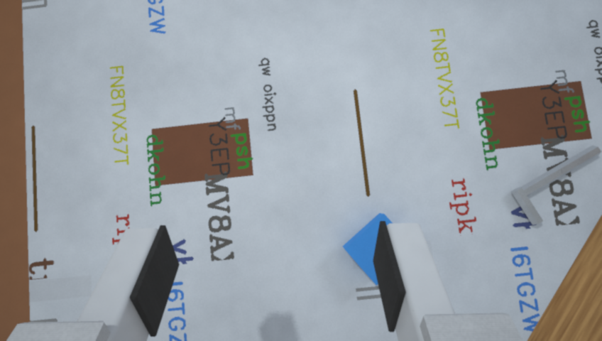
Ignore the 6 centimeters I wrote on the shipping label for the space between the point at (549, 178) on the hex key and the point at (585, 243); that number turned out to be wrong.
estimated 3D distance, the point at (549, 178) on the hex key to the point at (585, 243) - 5 centimeters
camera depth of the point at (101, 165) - 23 centimeters
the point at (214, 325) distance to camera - 22 centimeters
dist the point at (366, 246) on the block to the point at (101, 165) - 18 centimeters
